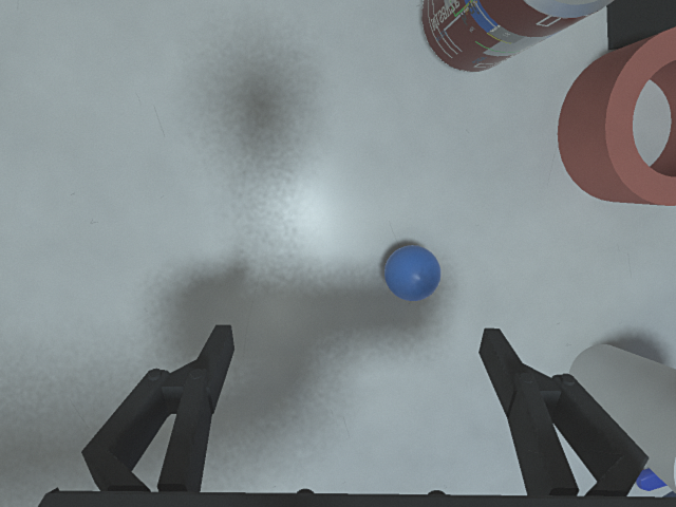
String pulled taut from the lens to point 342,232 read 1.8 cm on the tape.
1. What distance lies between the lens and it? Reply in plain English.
I think there's been a mix-up: it looks like 30.7 cm, not 1.8 cm.
